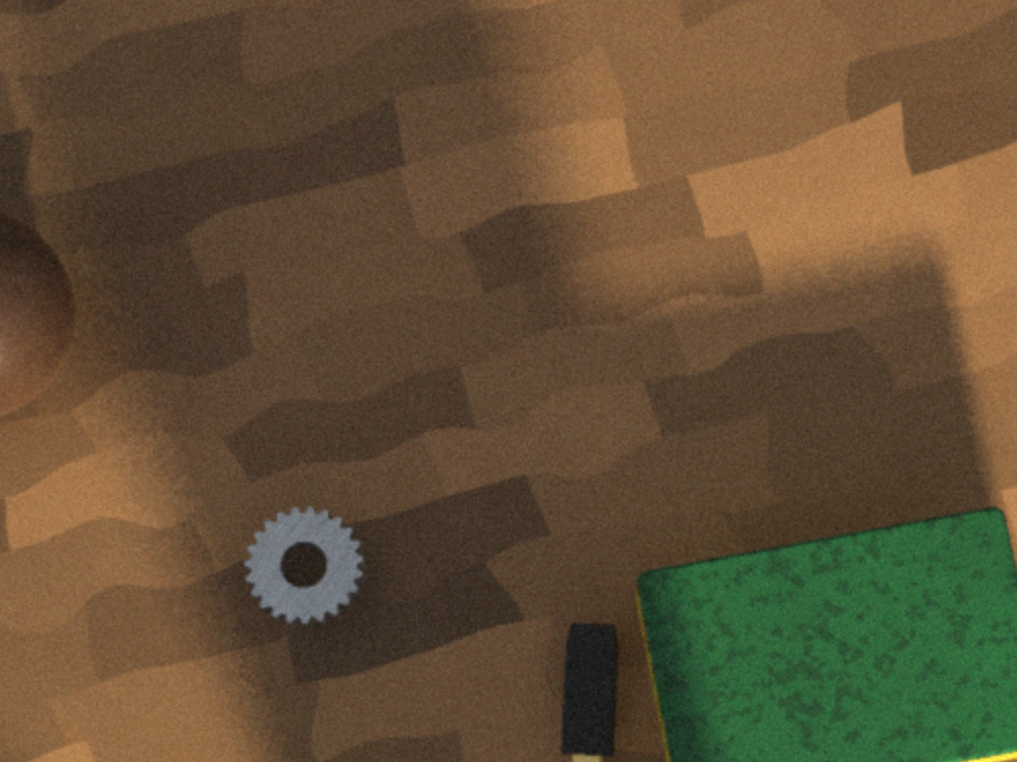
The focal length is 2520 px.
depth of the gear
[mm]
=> 660
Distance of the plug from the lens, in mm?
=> 654
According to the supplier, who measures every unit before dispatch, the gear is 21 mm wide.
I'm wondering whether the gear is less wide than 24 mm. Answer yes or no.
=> Yes
